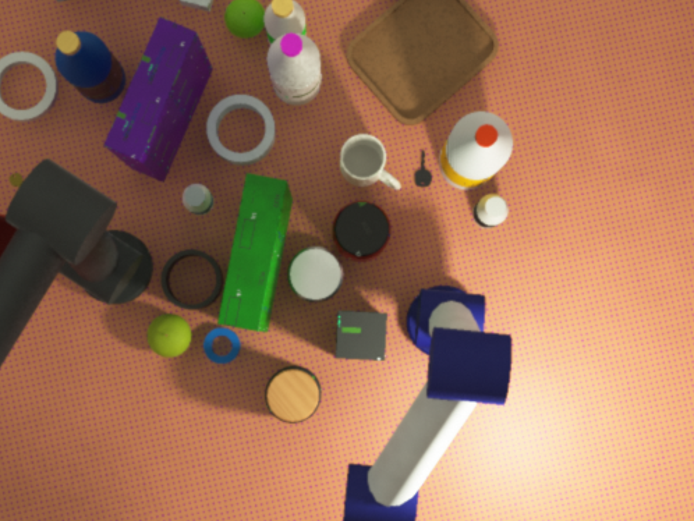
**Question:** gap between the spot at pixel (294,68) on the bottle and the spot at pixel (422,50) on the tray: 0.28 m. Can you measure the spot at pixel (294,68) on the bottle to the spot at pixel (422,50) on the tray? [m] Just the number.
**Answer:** 0.28

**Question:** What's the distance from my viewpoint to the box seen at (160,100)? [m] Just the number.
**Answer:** 1.92

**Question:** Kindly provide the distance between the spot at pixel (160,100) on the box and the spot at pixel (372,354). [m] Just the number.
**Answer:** 0.42

